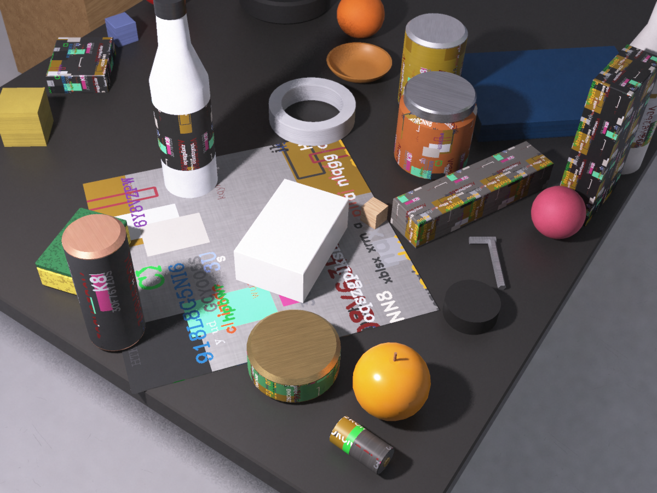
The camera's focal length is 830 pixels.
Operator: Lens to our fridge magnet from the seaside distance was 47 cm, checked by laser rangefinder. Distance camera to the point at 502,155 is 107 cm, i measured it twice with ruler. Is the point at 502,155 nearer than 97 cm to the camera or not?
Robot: No.
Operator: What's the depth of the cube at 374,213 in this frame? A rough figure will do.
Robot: ~101 cm.
